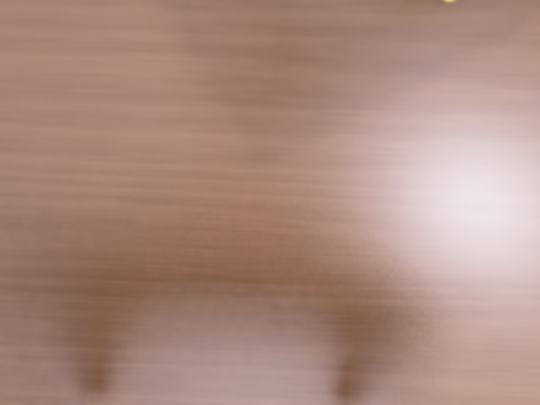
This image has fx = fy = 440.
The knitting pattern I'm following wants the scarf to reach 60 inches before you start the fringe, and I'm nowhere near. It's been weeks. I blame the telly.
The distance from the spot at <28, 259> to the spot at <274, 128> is 2.5 inches.
